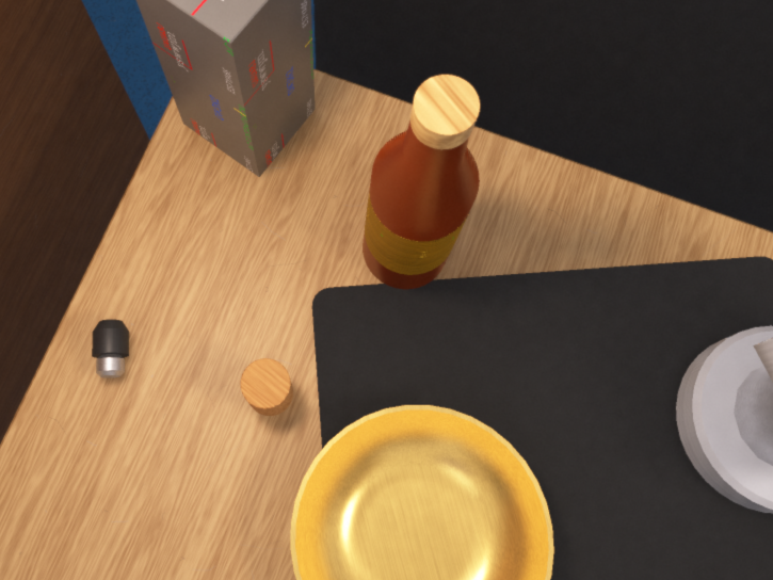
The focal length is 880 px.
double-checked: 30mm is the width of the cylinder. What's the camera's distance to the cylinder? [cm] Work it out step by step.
Actual size = 3.0 cm (given)
Opposite edges: (245, 397), (288, 376)
Apparent size = sqrt((288 - 245)**2 + (397 - 376)**2) = 48 px
Depth = focal length * actual size / apparent size = 880 * 3.0 / 48 = 55.0 cm
